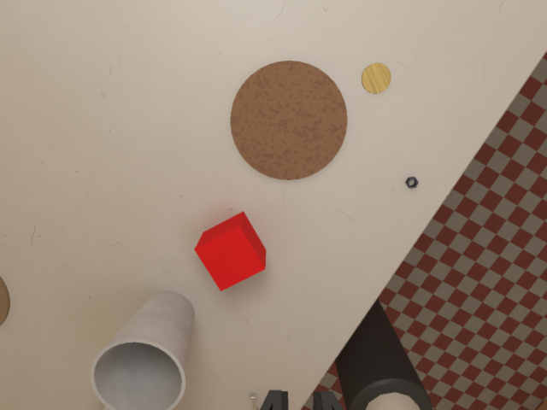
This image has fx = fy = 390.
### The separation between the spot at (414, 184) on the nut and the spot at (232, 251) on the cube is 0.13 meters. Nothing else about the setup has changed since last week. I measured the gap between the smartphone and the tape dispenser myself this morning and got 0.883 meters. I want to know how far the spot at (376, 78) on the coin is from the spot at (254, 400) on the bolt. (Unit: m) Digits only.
0.253

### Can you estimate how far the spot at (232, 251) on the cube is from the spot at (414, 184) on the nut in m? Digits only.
0.13

